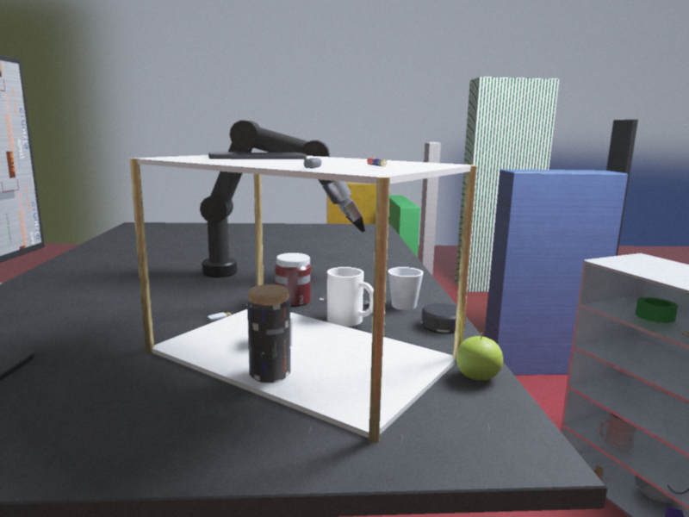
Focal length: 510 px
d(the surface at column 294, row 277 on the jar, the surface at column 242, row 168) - 44 centimetres
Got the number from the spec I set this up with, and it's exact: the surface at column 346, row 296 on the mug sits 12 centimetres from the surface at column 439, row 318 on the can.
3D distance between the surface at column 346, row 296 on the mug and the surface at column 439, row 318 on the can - 12 centimetres
